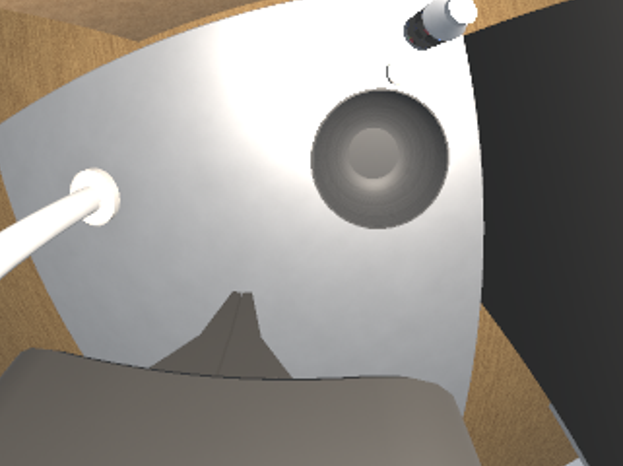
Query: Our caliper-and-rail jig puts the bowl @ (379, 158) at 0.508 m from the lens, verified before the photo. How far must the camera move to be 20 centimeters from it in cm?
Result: 30.8 centimeters
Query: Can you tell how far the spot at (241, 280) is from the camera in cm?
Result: roughly 59.6 centimeters
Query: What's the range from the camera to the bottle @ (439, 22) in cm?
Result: roughly 32.1 centimeters
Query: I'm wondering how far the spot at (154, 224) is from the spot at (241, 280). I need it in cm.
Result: roughly 19.3 centimeters
